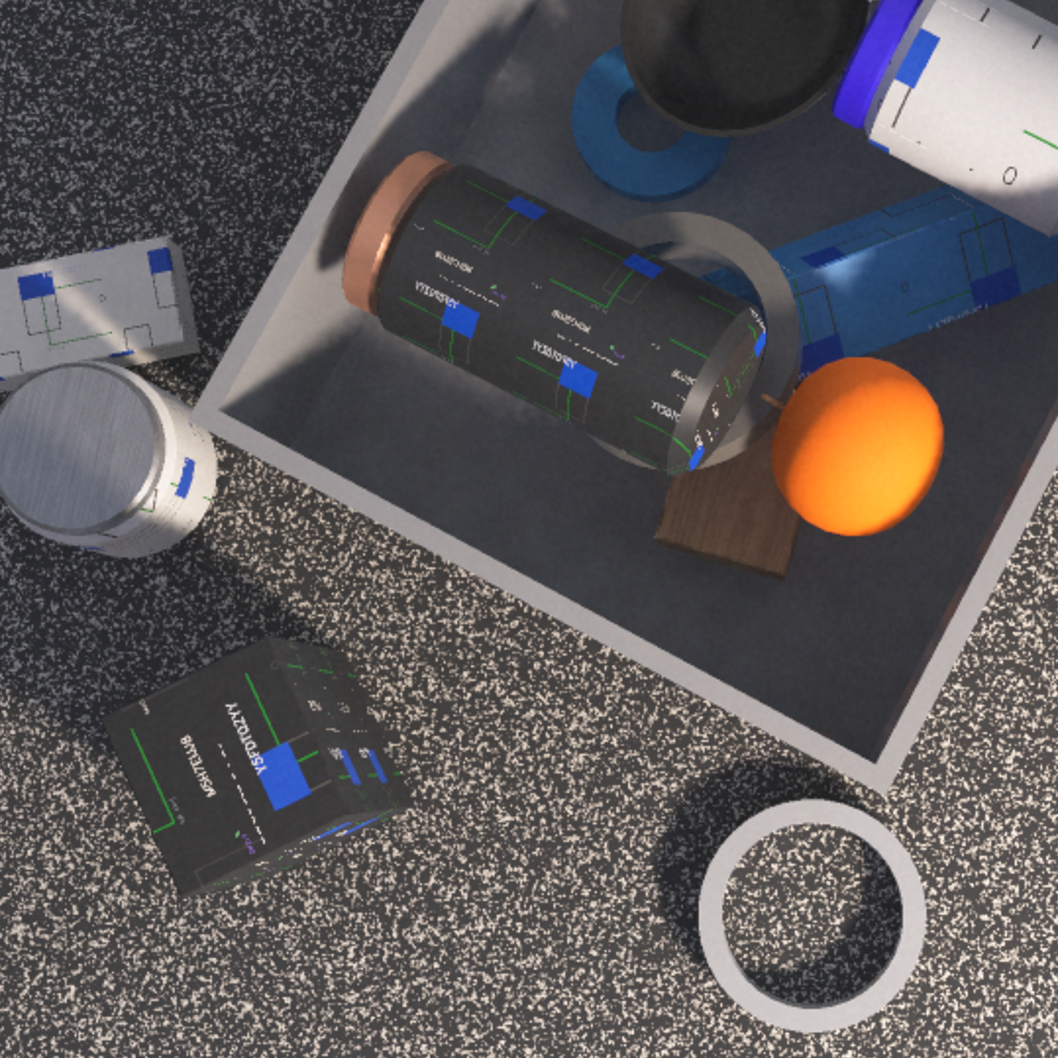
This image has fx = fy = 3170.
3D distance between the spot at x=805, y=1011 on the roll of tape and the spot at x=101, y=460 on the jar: 0.37 meters
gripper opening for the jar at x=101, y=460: 0.07 meters
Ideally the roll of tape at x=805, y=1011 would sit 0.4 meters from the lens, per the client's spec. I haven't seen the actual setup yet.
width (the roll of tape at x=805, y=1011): 0.09 meters
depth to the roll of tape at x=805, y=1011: 1.31 meters
